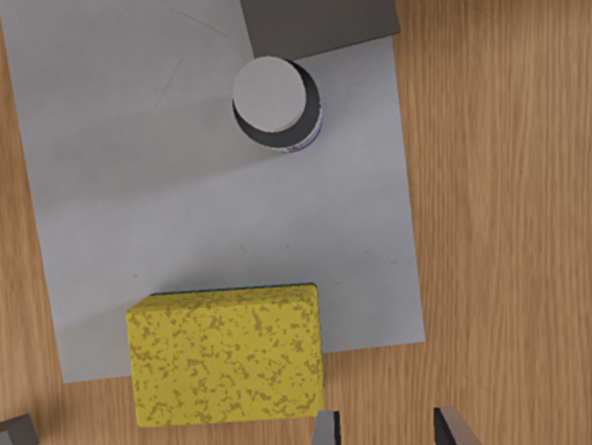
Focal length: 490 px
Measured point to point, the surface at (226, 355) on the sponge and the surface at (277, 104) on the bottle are 14.7 centimeters apart.
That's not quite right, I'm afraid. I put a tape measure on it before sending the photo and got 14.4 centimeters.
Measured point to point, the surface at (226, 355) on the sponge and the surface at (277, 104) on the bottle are 14.4 centimeters apart.
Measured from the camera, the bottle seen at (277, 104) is 20 centimeters away.
